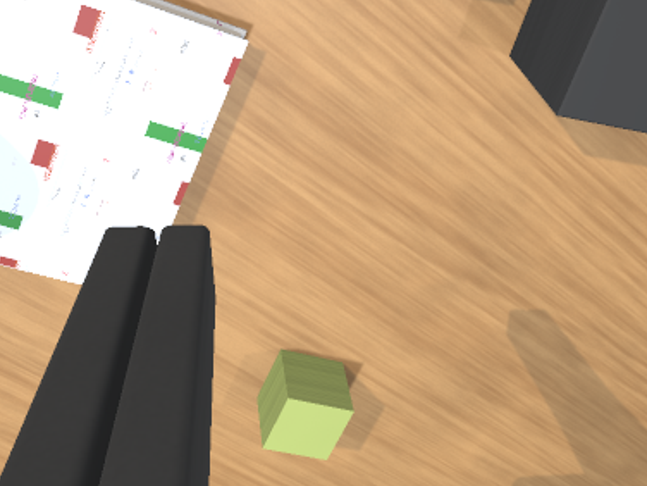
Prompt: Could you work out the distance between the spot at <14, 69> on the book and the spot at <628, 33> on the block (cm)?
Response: Approximately 21.2 cm.

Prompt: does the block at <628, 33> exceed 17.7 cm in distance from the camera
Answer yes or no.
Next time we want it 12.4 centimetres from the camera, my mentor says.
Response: yes

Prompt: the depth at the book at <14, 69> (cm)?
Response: 31.5 cm, roughly.

